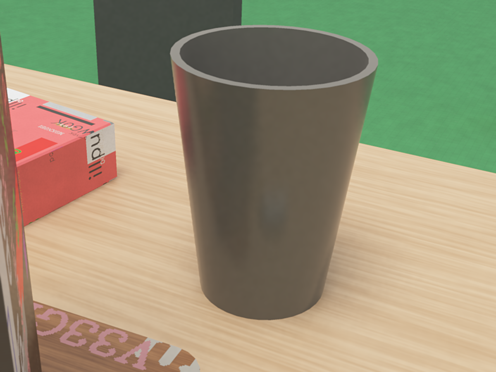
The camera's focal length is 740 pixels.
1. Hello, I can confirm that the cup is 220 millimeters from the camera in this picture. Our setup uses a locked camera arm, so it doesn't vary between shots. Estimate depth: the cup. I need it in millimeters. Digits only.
220
